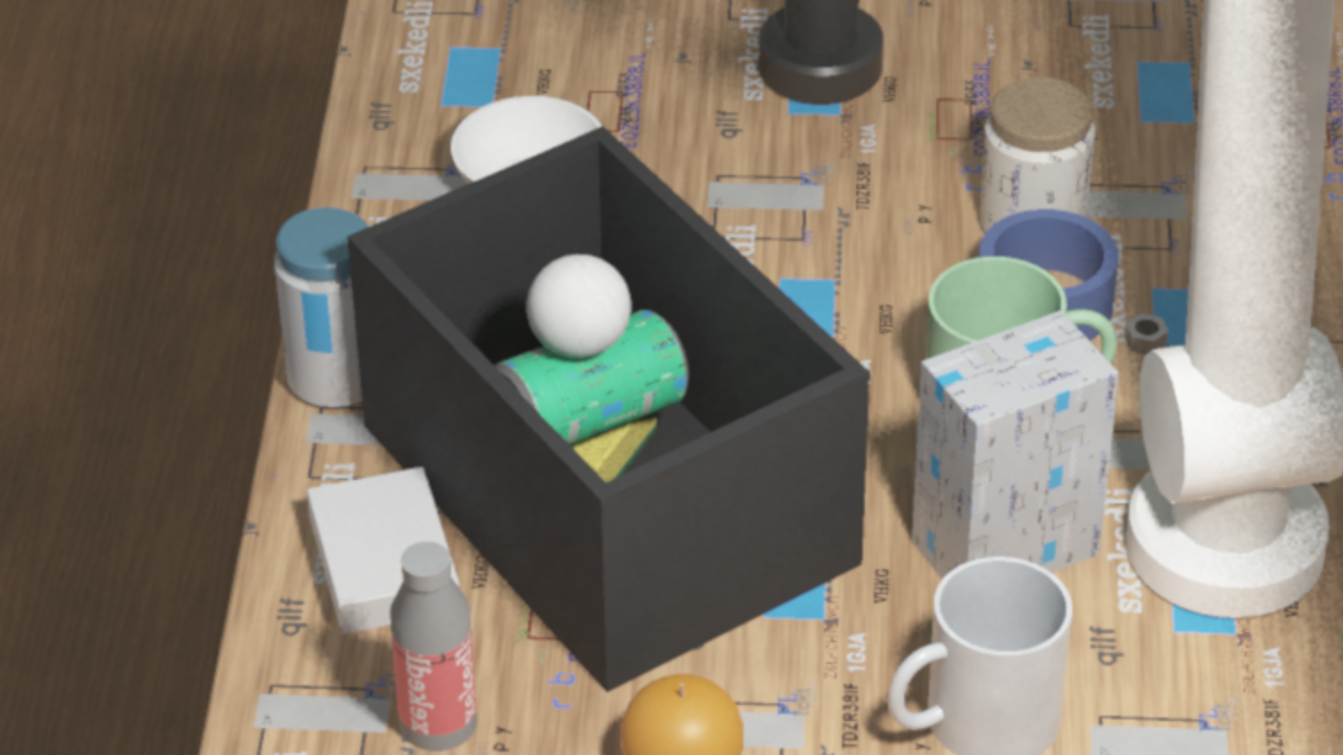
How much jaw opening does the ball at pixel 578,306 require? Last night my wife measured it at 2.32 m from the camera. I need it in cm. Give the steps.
Depth = 232.0 cm (given)
Opposite edges: (528, 306), (628, 306)
Span in pixels = 628 - 528 = 100 px
Focal length ≈ 3630 px
Actual span = depth × span in pixels / focal length = 232.0 × 100 / 3630 = 6.4 cm
